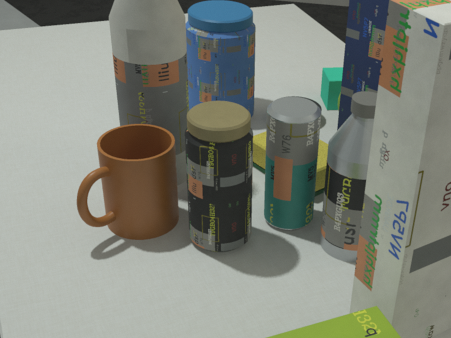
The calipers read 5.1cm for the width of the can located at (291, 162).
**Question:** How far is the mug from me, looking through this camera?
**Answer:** around 66cm

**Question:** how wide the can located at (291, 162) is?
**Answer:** 5.1cm

